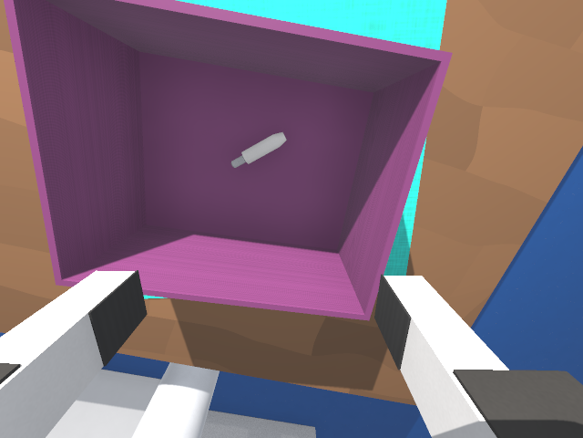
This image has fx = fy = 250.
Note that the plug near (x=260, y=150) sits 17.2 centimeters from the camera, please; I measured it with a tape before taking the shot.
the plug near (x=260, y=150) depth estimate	17.2 centimeters.
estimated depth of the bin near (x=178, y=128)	17.5 centimeters.
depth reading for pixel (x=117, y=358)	106.7 centimeters.
